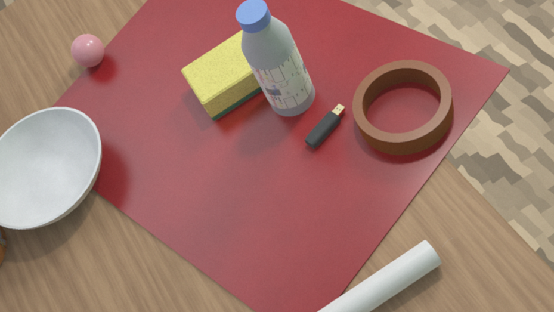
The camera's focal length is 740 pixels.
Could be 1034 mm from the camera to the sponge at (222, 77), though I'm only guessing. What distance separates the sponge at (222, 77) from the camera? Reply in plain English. Close to 793 mm.
